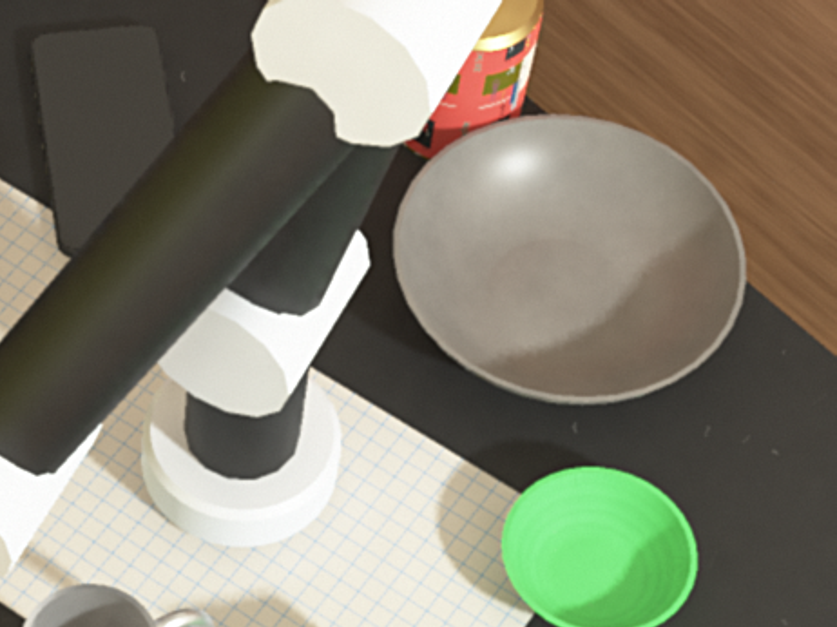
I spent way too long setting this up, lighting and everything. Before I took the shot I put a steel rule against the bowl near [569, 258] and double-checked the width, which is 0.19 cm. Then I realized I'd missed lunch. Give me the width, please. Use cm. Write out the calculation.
0.19 cm can't be right, so I'll go by the picture.
Depth ~ 148.6 cm
Edges: (395, 259), (743, 259)
Apparent span = 743 - 395 = 348 px
Focal length ~ 2730 px
Physical span = depth * apparent span / focal length = 148.6 * 348 / 2730 = 18.9 cm
